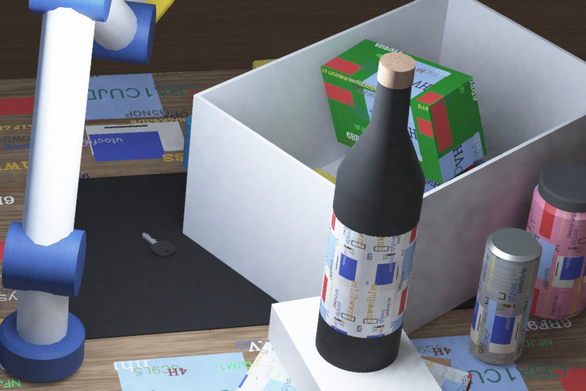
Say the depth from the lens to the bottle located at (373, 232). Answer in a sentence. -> The z-distance from the camera to the bottle located at (373, 232) is 1.79 m.
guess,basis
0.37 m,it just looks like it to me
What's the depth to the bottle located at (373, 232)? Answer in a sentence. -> The camera sees the bottle located at (373, 232) at a depth of 1.79 m.
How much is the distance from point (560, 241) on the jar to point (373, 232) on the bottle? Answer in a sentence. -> Point (560, 241) on the jar and point (373, 232) on the bottle are 0.34 m apart.
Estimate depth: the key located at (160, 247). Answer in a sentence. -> The camera sees the key located at (160, 247) at a depth of 2.17 m.
